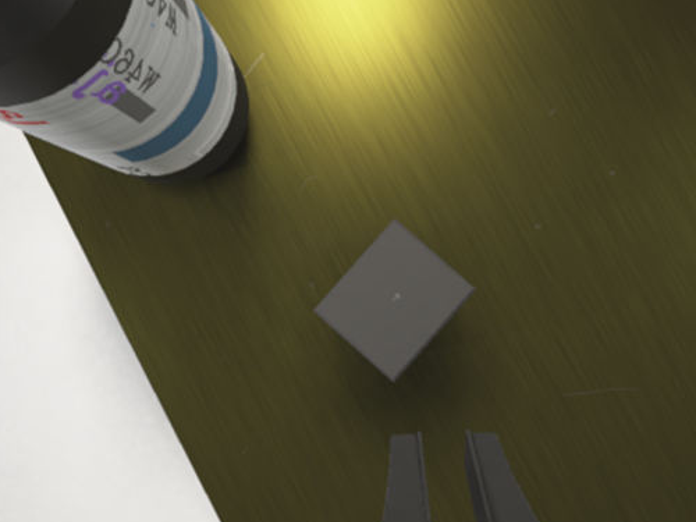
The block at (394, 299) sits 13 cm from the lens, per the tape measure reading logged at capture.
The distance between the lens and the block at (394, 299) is 13 cm.
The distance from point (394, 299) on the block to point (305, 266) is 6 cm.
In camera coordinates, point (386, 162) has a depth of 18 cm.
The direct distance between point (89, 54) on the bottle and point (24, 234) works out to 12 cm.
